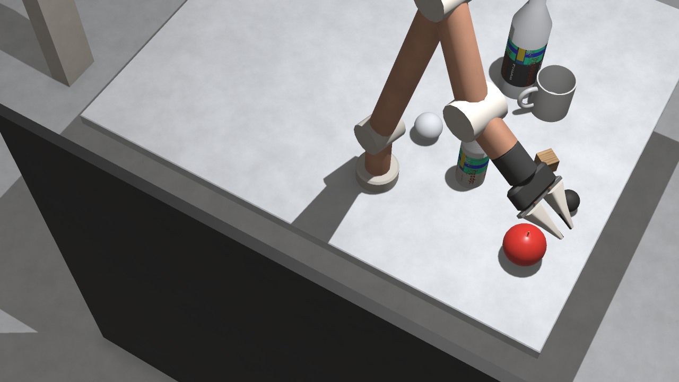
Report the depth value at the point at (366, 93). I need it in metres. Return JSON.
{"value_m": 1.93}
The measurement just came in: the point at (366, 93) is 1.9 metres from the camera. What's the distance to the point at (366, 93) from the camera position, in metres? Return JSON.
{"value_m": 1.9}
